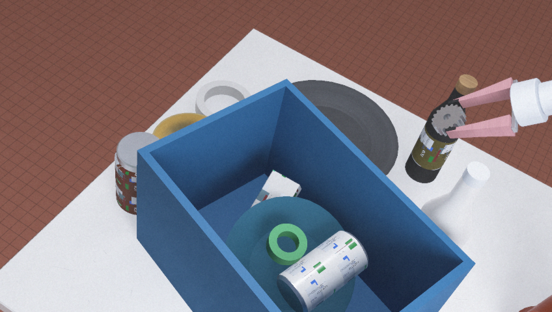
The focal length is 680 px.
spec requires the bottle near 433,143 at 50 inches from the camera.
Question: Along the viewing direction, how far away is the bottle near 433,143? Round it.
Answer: 45 inches

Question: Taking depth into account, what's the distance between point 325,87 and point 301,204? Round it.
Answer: 15 inches

